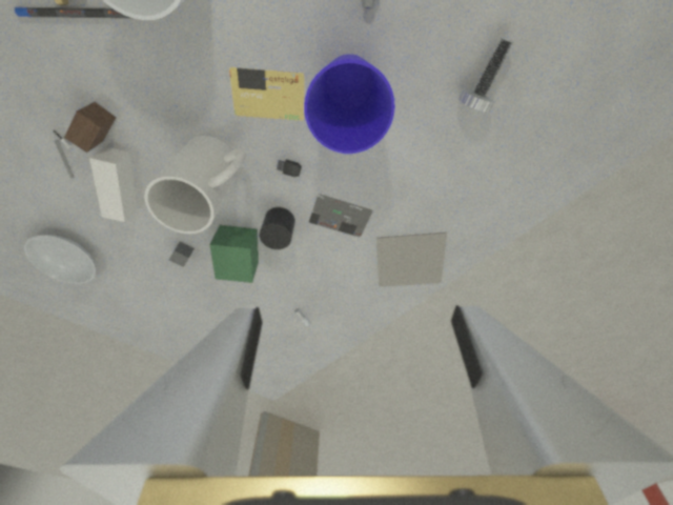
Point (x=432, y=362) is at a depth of 193 cm.
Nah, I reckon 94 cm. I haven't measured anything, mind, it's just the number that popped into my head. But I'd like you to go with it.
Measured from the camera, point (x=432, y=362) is 193 cm away.
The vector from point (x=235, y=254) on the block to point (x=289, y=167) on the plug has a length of 15.2 cm.
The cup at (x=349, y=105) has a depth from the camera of 40.7 cm.
